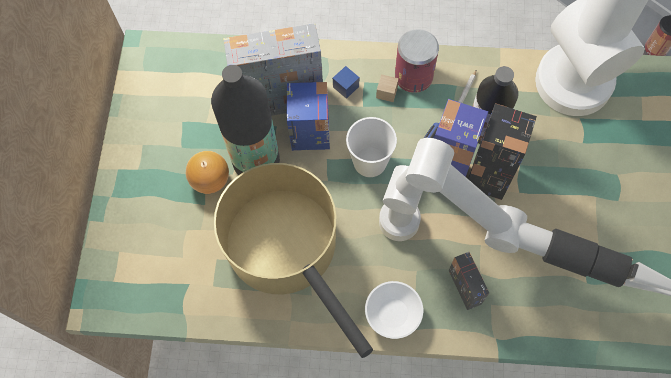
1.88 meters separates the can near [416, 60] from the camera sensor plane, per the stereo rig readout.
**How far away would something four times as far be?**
7.52 meters

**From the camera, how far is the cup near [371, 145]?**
1.95 meters

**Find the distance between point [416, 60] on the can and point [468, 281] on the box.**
0.56 meters

